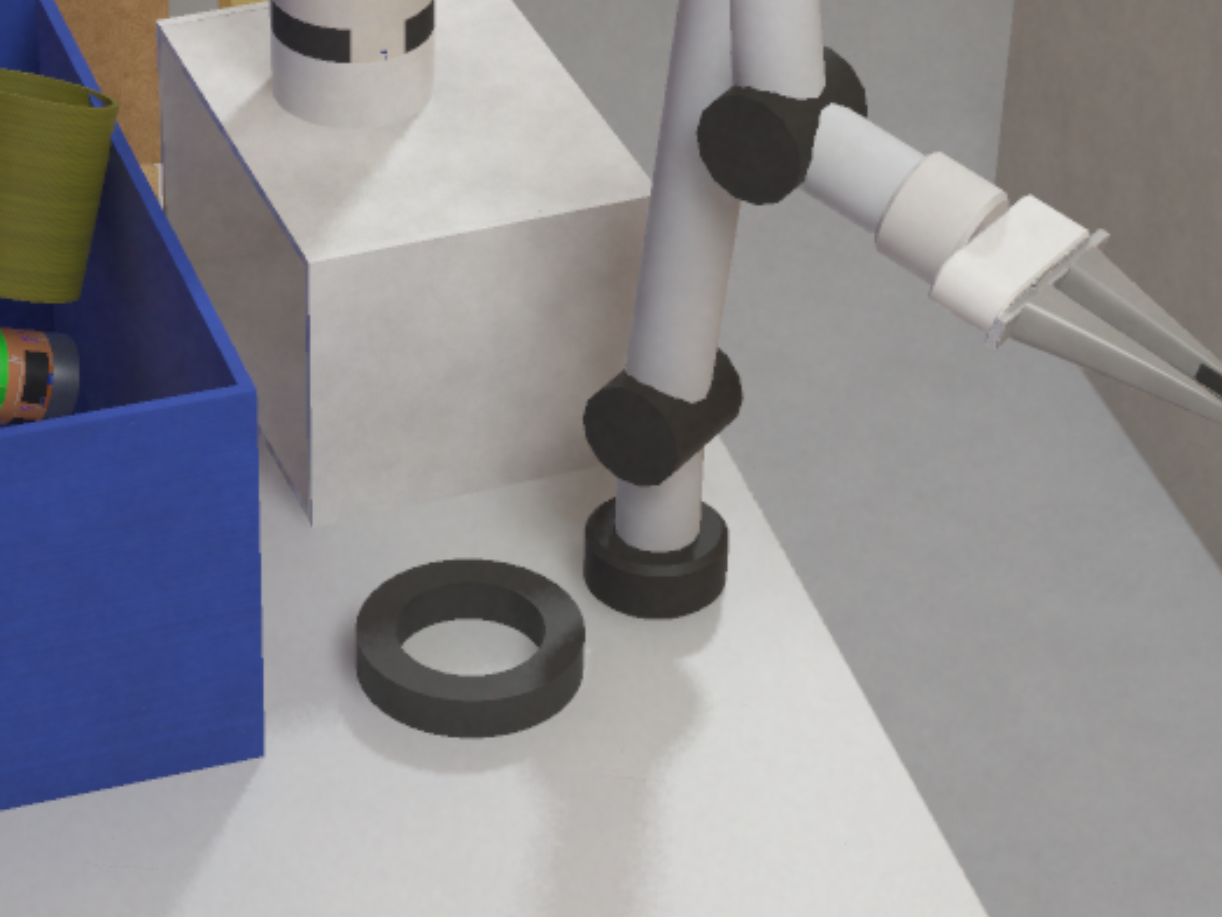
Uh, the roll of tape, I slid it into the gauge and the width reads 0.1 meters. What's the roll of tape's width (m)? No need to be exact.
0.1

